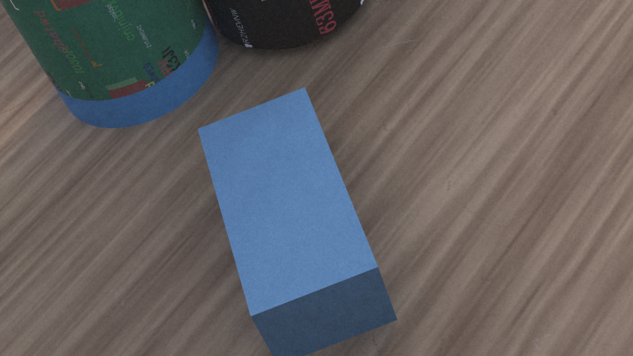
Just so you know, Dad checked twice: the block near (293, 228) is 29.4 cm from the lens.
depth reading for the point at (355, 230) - 28.8 cm.
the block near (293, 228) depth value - 29.4 cm.
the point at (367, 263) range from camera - 27.9 cm.
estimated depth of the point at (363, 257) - 28.1 cm.
